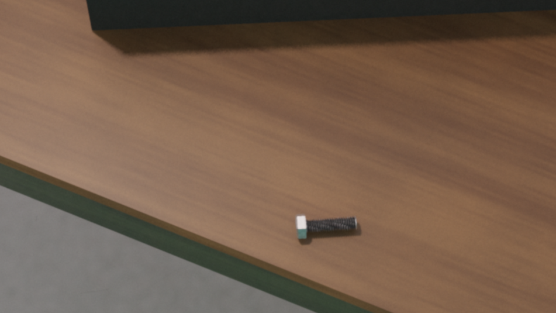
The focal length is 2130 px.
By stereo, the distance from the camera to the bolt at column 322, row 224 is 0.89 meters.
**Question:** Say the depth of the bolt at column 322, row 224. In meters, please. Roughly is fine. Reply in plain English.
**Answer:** 0.89 meters.

